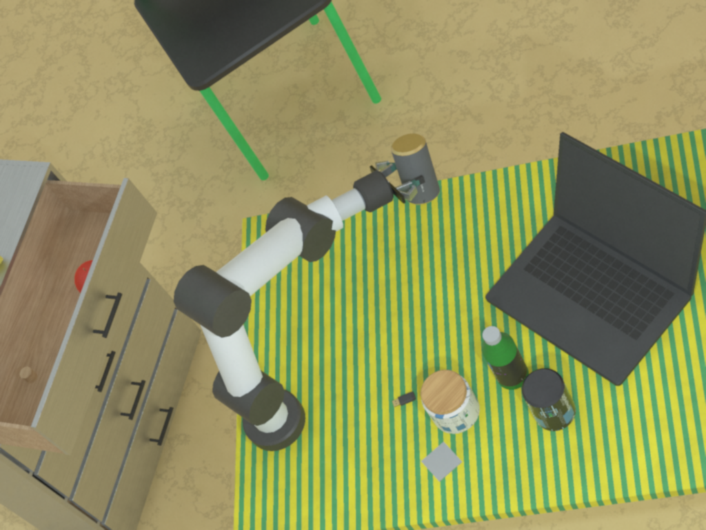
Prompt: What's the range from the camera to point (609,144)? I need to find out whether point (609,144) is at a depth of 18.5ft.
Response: 12.2ft.

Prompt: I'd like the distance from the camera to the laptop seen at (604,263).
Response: 8.7ft.

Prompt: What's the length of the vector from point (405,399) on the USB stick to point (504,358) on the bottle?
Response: 0.8ft.

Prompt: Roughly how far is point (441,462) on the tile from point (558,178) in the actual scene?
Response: 1.9ft.

